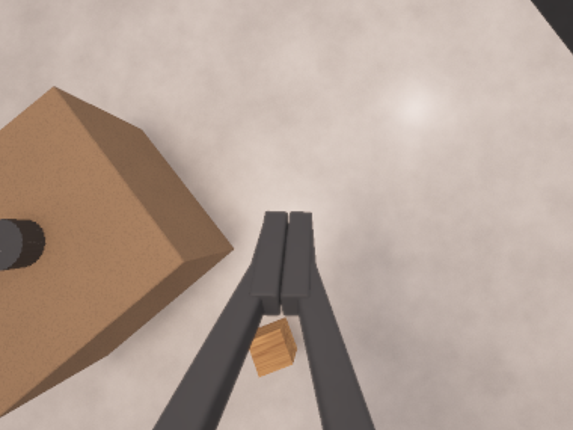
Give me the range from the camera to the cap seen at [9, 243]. 0.192 m.
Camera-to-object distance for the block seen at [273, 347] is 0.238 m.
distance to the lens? 0.238 m.
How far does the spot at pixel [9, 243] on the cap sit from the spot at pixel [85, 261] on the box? 0.04 m.
